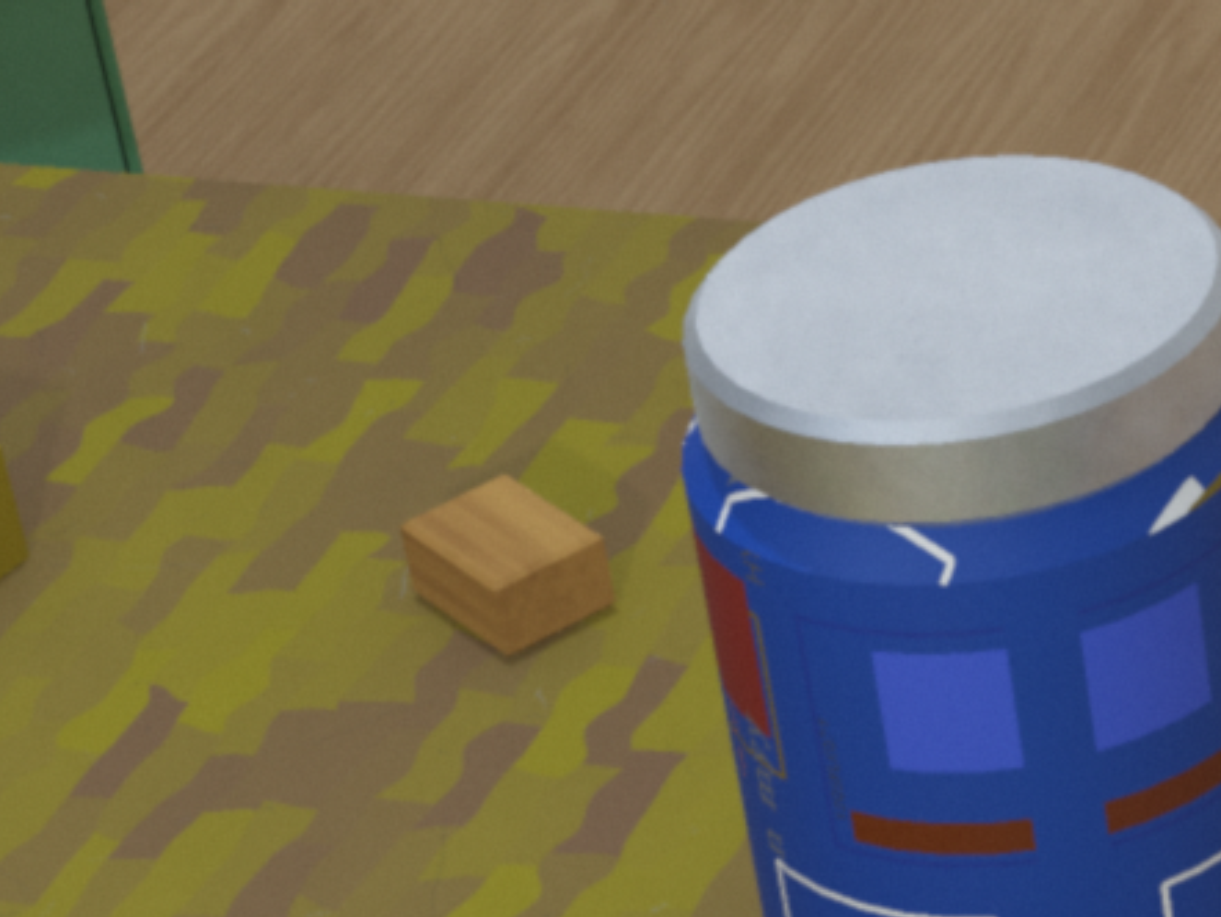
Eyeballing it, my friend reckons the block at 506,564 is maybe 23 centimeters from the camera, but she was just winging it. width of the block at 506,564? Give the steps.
Depth ≈ 85.4 cm
Opposite edges: (432, 601), (583, 526)
Apparent size = √((583 - 432)² + (601 - 526)²) = 169 px
Focal length ≈ 5530 px
Real size = depth · apparent size / focal length = 85.4 · 169 / 5530 = 2.6 cm
